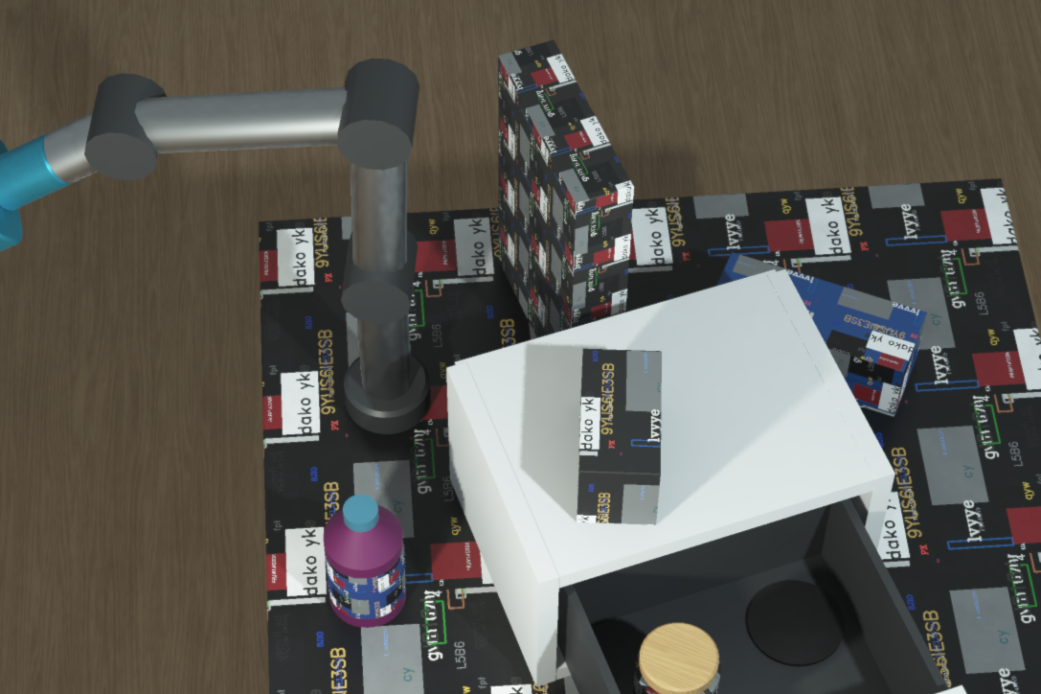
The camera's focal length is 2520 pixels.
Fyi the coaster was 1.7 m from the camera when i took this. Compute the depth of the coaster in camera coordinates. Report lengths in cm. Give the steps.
Depth = 170.0 cm (given)
No estimate is needed, so the answer is 170.0 cm.
